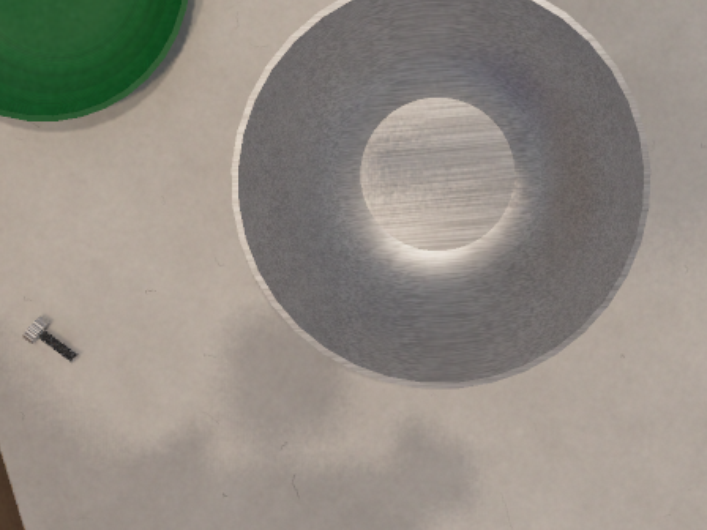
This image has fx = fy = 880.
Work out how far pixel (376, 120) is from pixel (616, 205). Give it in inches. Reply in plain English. approx 5.1 in
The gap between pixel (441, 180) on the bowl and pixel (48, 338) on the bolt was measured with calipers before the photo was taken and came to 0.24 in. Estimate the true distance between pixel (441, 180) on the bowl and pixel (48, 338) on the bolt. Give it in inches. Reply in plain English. It looks closer to 8.9 in, so I'd double-check that 0.24 in.
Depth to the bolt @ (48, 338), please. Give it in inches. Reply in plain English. The depth is 18.9 in.
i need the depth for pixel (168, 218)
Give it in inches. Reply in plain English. Close to 18.6 in.
